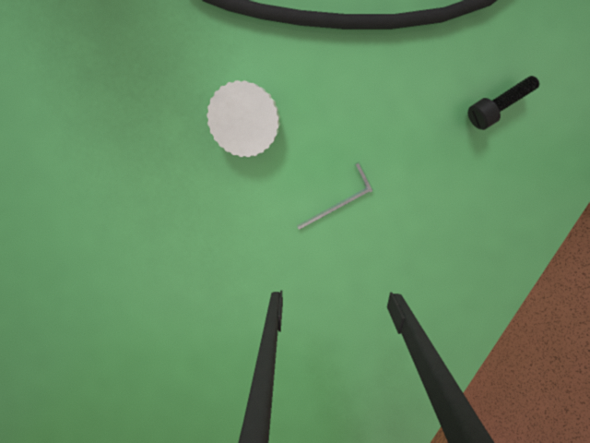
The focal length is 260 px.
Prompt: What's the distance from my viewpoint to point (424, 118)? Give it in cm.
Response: 15 centimeters

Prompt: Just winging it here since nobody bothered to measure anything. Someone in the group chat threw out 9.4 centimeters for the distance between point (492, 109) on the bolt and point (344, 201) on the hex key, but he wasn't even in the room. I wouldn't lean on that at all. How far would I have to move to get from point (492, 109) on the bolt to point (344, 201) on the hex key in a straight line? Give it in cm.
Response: 9 centimeters

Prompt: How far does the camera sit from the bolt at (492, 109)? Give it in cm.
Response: 13.4 centimeters

